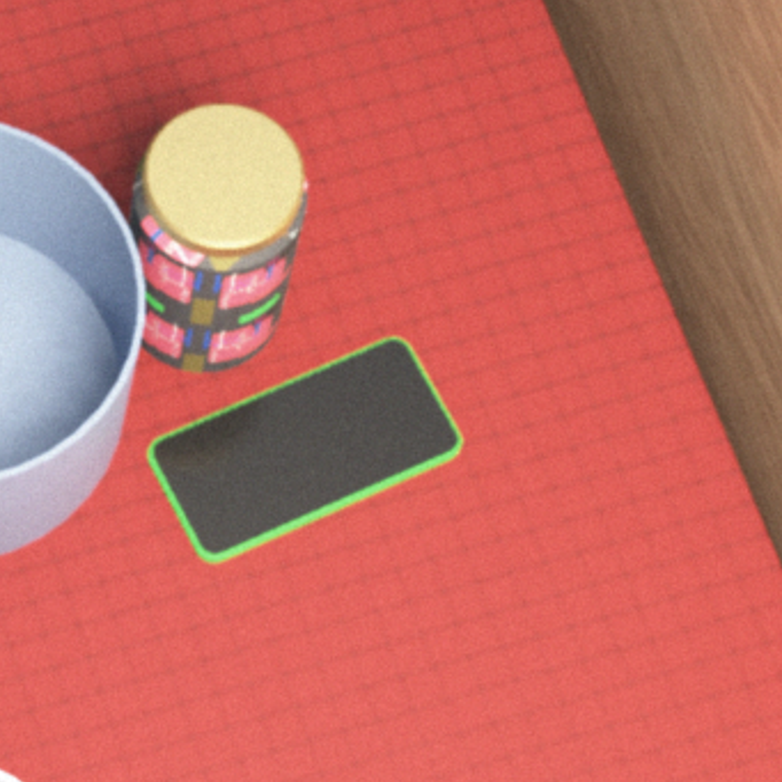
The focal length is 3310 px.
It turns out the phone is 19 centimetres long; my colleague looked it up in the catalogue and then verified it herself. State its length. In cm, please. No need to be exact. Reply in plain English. 19 centimetres.
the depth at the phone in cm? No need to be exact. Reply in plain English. 214 centimetres from the camera.
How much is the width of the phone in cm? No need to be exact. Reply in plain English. 9 centimetres wide.
